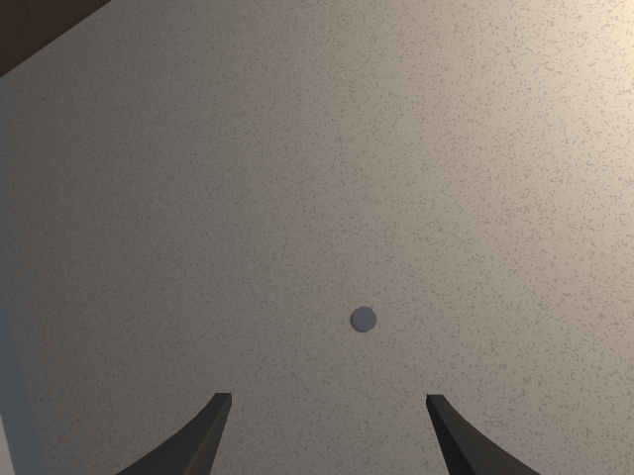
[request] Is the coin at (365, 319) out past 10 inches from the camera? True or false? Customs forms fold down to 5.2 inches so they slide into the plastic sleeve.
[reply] True
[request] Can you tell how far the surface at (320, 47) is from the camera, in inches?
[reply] Approximately 14 inches
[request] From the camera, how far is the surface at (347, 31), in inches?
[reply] Approximately 13.8 inches
